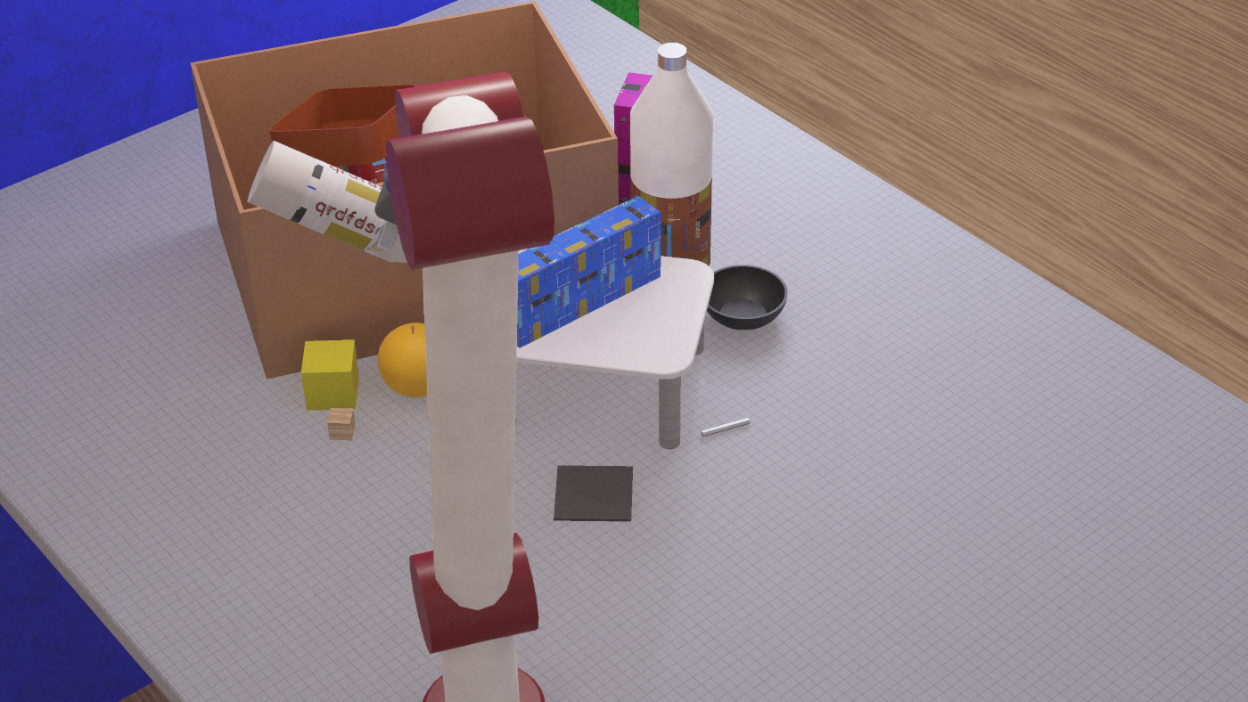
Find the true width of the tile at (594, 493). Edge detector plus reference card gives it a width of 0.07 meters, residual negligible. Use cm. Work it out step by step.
True size = 7.0 cm (as stated)
So the width is 7.0 cm.
